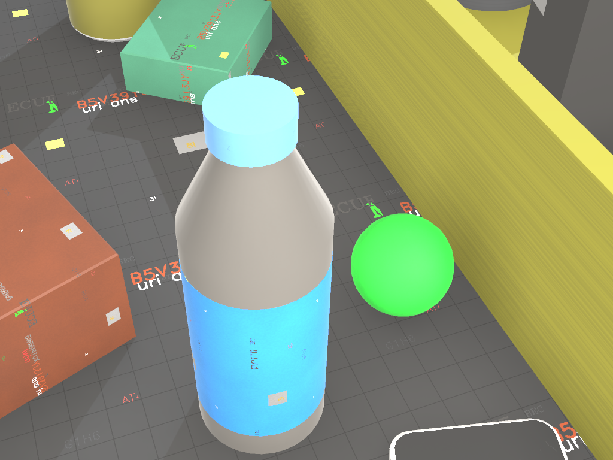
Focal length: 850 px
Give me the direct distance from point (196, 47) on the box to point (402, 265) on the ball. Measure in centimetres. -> 22 centimeters
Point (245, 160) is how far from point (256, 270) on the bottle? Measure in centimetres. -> 4 centimeters
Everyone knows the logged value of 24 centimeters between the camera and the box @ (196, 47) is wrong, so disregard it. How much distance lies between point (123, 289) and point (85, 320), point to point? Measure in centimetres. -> 2 centimeters
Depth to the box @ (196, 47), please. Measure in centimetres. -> 52 centimeters
